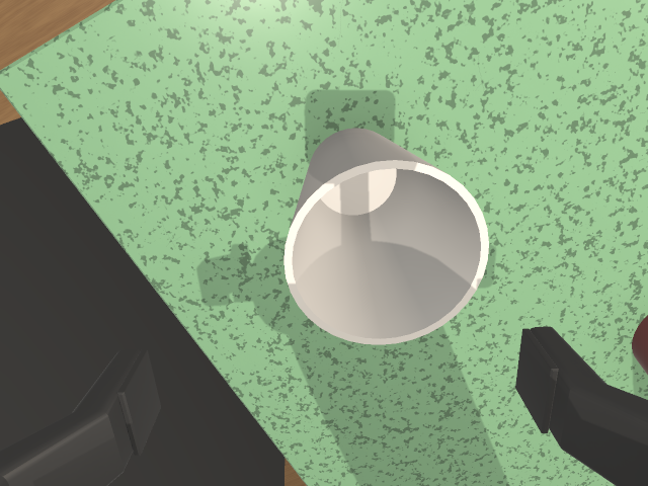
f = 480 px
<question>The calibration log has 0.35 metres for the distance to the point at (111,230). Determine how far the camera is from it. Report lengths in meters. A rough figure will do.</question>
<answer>0.35 metres</answer>
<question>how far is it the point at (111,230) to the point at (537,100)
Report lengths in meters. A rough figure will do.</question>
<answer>0.31 metres</answer>
